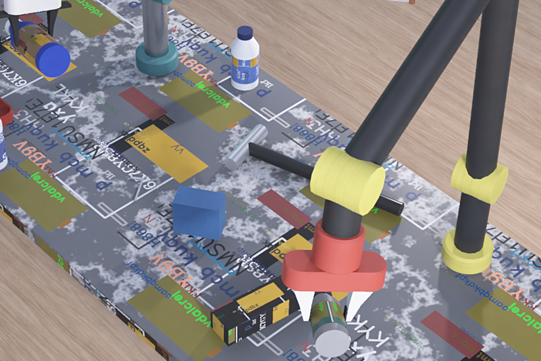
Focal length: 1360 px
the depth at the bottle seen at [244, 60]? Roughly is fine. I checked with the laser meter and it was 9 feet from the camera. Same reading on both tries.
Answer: 9 feet
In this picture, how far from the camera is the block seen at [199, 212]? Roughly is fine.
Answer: 8 feet
